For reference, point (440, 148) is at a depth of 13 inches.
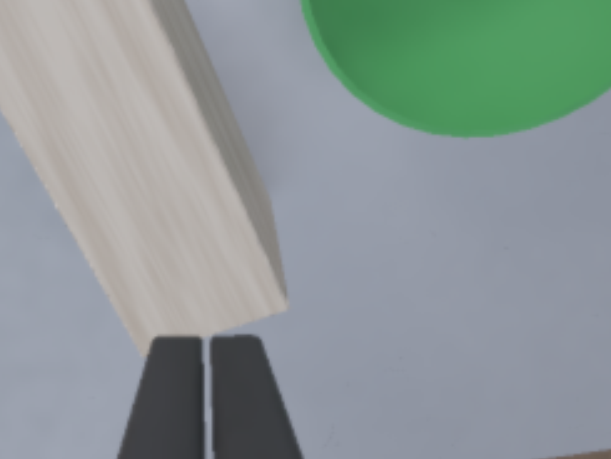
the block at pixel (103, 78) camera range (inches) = 8.5
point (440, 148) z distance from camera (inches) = 13
